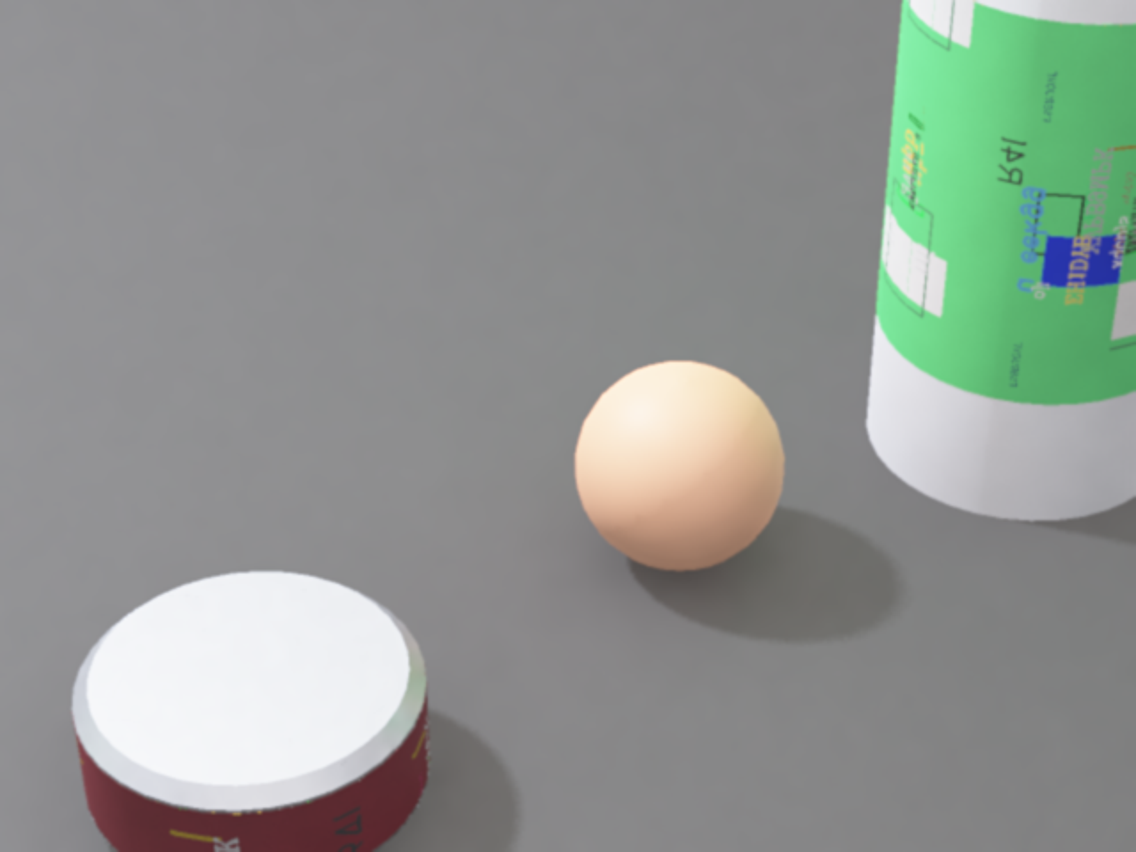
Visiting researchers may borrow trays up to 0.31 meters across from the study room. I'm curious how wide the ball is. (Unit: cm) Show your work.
Depth ≈ 66.4 cm
Edges: (575, 465), (783, 465)
Span in pixels = 783 − 575 = 208 px
Focal length ≈ 2480 px
Real span = depth × span in pixels / focal length = 66.4 × 208 / 2480 = 5.6 cm
